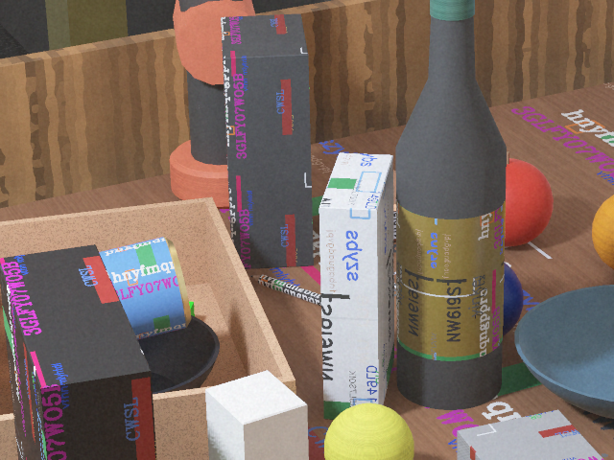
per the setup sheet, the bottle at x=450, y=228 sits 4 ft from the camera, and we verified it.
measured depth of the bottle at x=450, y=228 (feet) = 4
